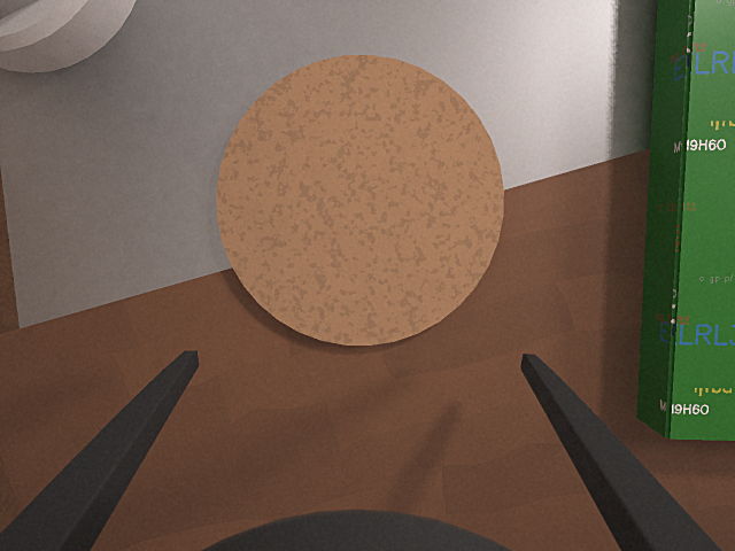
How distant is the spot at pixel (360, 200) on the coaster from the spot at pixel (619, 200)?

3.6 in

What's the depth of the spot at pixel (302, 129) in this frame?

6 in

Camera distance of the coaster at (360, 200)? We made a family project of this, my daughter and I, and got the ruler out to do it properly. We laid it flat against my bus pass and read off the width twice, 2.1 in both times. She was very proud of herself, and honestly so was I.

6.1 in

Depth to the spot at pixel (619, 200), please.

6.1 in

